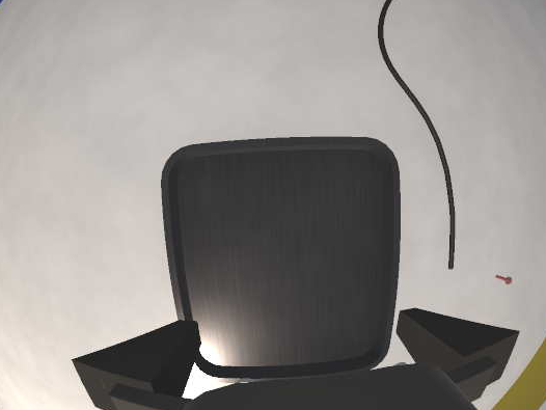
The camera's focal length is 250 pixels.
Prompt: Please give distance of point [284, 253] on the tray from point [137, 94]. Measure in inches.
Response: roughly 5.7 in

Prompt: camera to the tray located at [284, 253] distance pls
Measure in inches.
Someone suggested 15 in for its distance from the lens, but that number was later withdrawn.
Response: roughly 5.6 in

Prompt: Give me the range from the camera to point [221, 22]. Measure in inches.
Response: roughly 5.5 in

